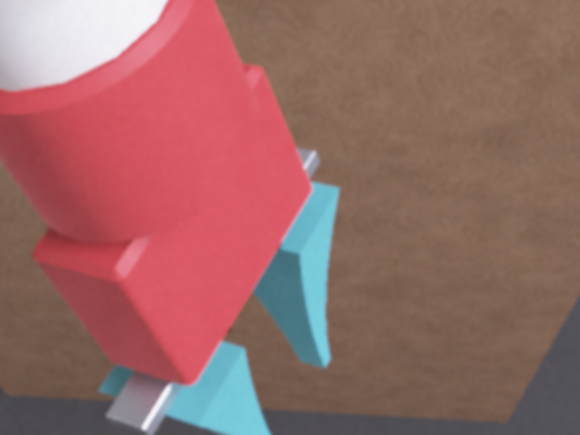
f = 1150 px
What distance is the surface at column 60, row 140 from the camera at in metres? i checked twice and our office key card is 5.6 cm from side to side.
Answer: 0.274m.
